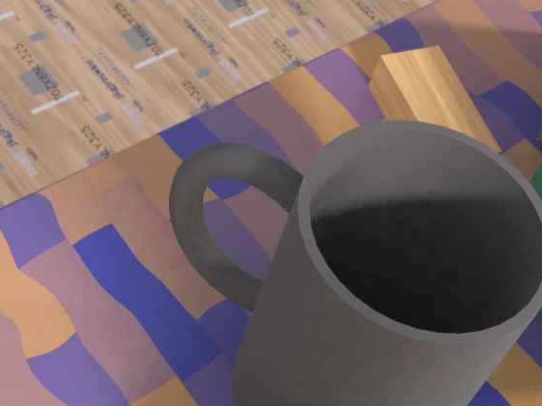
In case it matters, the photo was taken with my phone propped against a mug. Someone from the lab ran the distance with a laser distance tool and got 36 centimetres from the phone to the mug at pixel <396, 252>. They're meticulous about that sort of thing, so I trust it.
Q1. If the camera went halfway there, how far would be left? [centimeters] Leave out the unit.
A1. 18

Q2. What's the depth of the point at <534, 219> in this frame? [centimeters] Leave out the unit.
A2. 30.8

